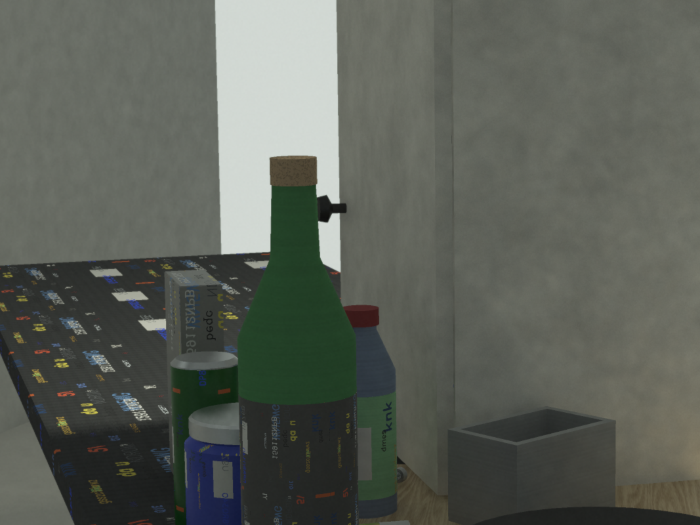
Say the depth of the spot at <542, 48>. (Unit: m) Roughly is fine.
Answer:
Approximately 1.36 m.
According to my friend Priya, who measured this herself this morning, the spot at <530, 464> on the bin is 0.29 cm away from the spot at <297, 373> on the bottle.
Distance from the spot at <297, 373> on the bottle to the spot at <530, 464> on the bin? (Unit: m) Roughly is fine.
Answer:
That 0.29 cm doesn't fit this picture. I'd estimate 0.29 m.
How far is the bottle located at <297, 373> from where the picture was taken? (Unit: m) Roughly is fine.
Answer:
Approximately 1.06 m.
